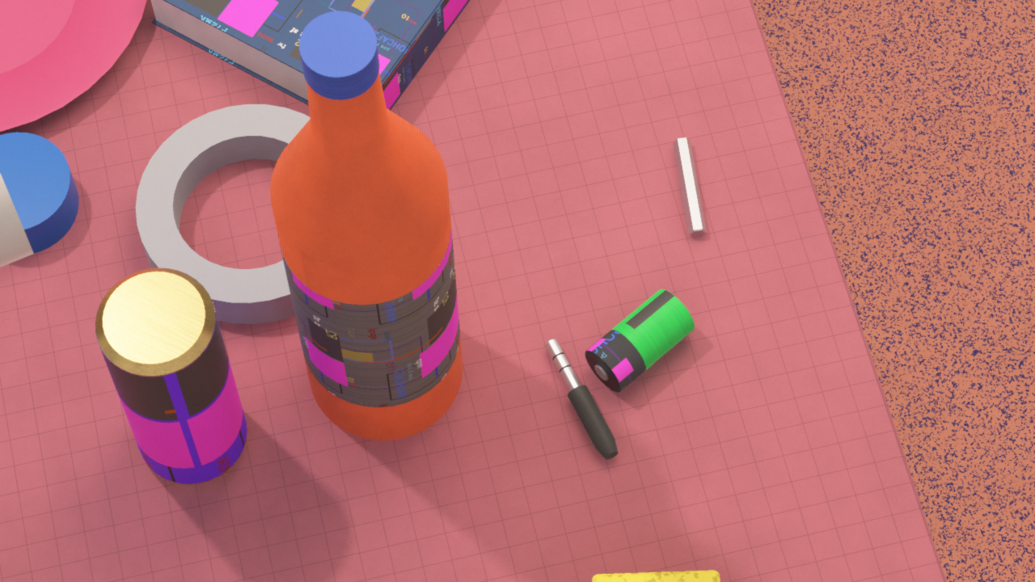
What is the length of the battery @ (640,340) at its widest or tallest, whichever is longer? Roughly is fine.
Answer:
around 5 centimetres
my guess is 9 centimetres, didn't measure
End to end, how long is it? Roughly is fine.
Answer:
around 5 centimetres
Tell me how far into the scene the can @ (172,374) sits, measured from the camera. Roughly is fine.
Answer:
around 109 centimetres
